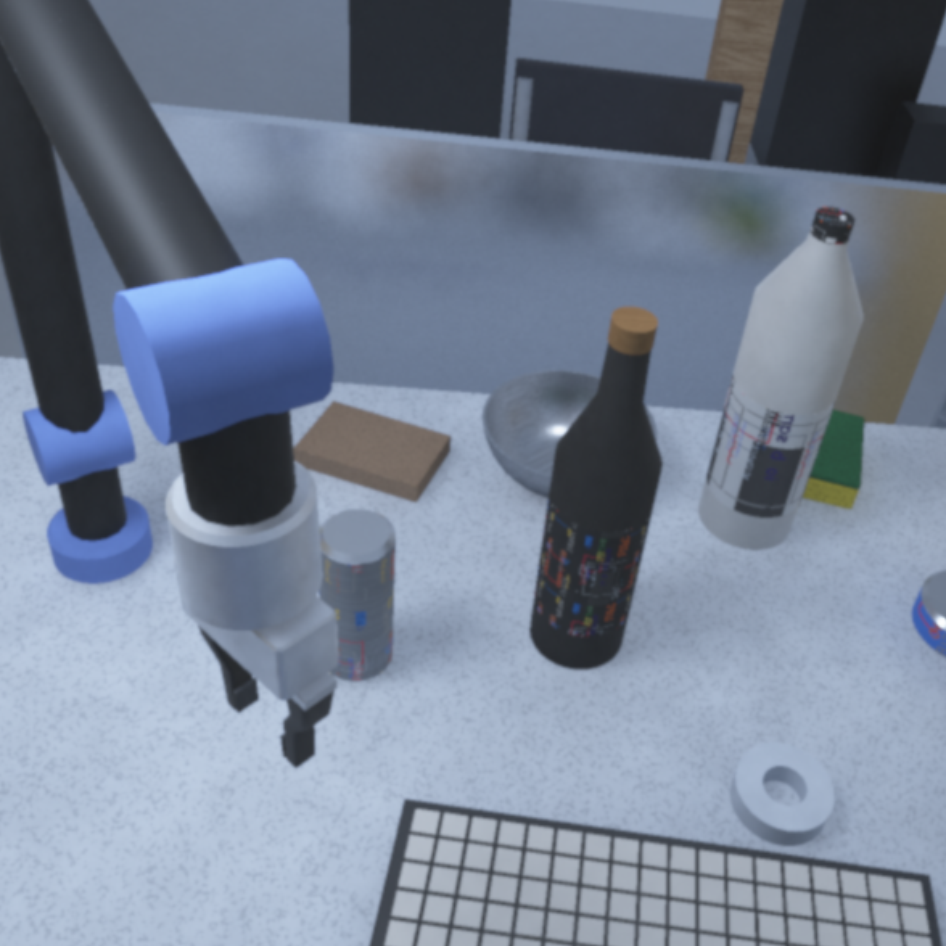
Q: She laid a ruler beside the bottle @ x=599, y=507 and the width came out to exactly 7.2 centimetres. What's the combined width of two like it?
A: That would be 14.4 centimetres.
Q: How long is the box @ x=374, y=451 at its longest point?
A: 12.5 centimetres.
